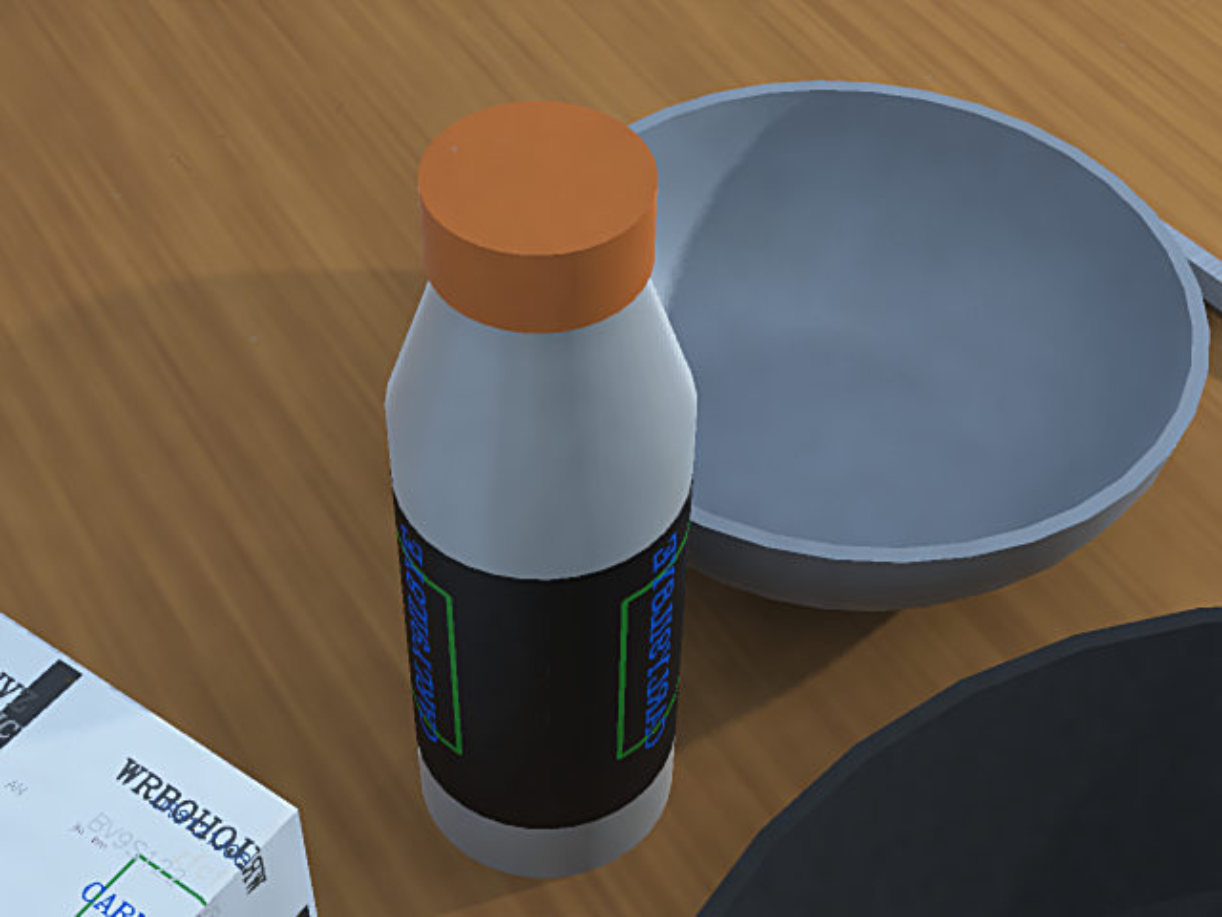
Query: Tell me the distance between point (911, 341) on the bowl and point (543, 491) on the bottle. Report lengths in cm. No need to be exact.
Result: Just about 17cm.
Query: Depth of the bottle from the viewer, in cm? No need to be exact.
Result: Close to 27cm.
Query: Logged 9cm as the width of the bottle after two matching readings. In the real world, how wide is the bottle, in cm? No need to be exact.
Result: 9cm
